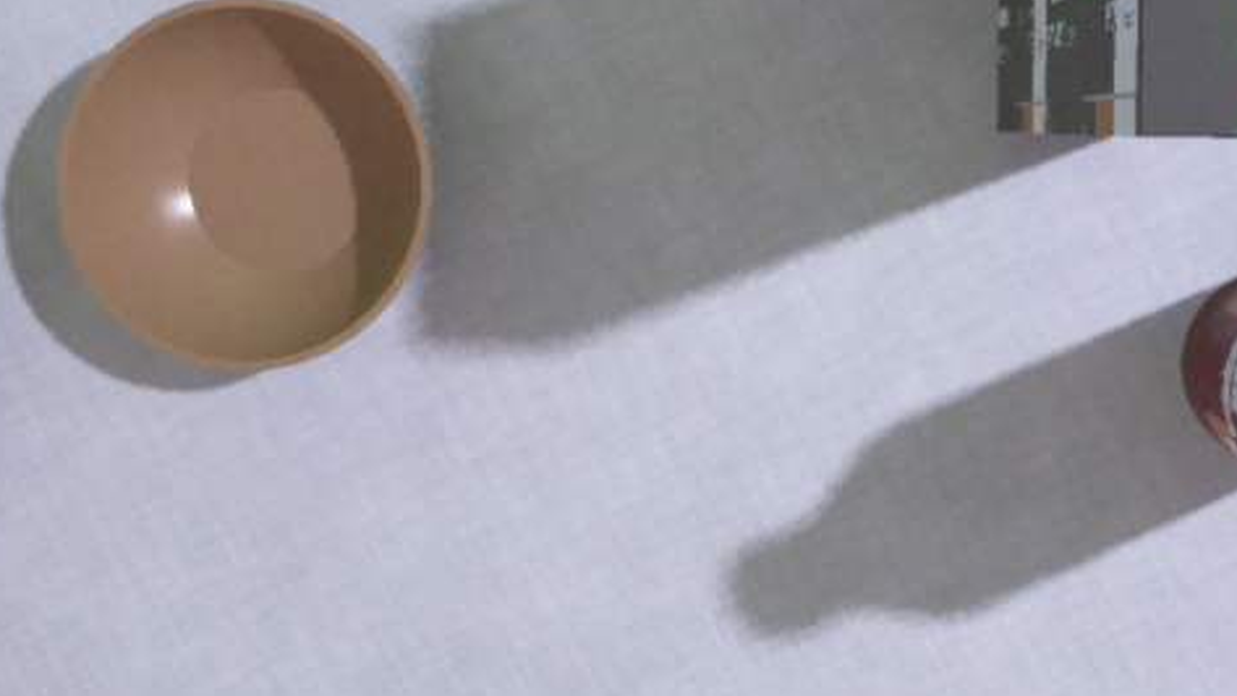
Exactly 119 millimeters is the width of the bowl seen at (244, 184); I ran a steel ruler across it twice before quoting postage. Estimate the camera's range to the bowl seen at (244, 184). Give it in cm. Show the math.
Actual span = 11.9 cm (as stated)
Endpoints: (111, 50), (376, 314)
Apparent span = √((376 − 111)² + (314 − 50)²) = 374 px
Focal length ≈ 1540 px
Depth = focal length × actual span ÷ apparent span = 1540 × 11.9 ÷ 374 = 49.0 cm
